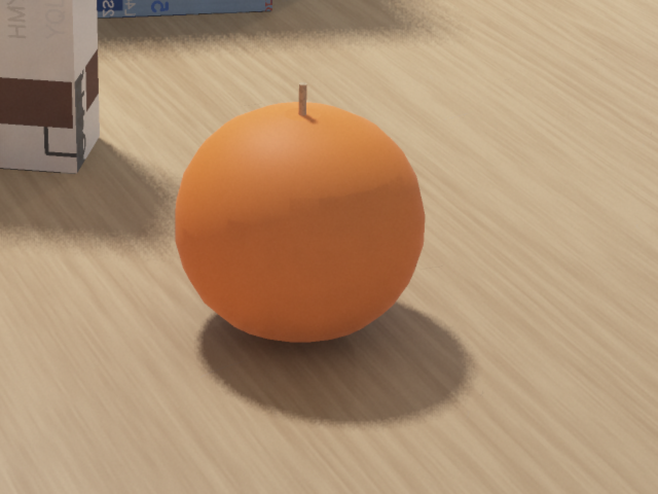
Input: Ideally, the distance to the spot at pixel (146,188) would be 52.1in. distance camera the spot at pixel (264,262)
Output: Measured from the camera, the spot at pixel (264,262) is 23.7in away.
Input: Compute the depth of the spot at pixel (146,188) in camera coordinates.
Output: The spot at pixel (146,188) sits 29.7in from the camera.
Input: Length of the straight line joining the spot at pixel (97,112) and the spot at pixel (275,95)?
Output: As the crow flies, the spot at pixel (97,112) to the spot at pixel (275,95) is 3.6in.
